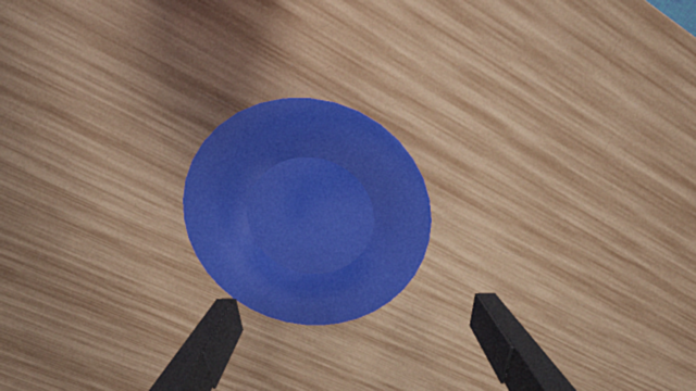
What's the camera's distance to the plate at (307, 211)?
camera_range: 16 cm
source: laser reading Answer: The depth is 16 cm.
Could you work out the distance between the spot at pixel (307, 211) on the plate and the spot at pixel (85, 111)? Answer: 14.5 cm
